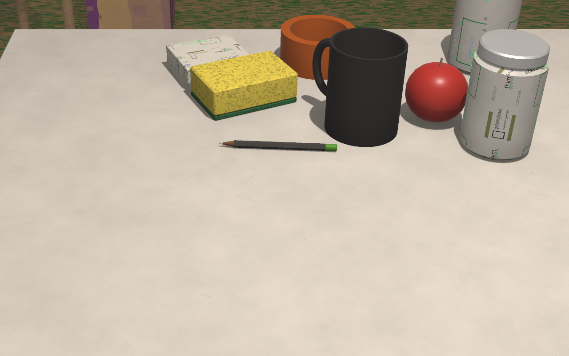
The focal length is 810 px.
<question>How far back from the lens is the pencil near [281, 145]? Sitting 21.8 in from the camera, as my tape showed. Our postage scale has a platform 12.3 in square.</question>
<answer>21.8 in</answer>
